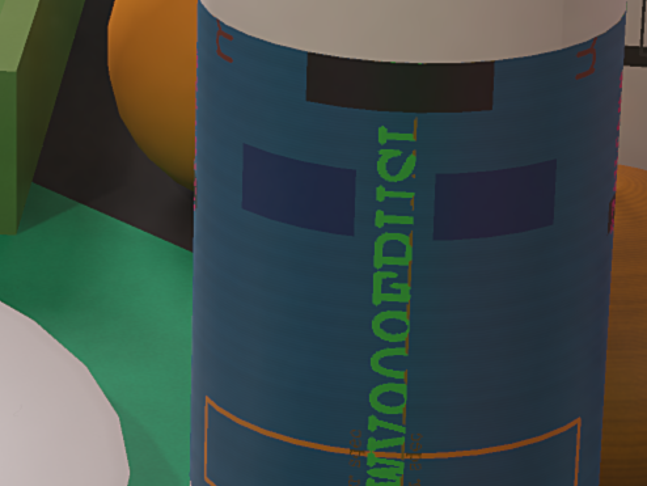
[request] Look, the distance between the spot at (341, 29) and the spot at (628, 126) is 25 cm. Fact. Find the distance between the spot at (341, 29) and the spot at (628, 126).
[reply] 25 cm.
